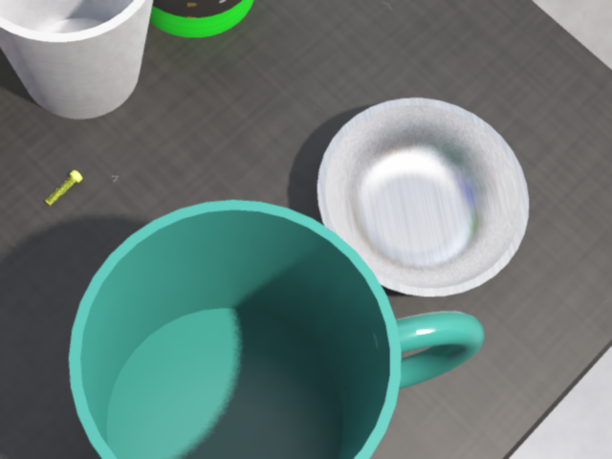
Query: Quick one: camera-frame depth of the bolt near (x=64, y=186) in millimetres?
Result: 412 millimeters.
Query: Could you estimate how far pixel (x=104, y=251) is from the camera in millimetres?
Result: 408 millimeters.
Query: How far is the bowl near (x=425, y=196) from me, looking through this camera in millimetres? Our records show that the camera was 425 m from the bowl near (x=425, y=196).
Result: That 425 m doesn't fit this picture. I'd estimate 425 millimeters.
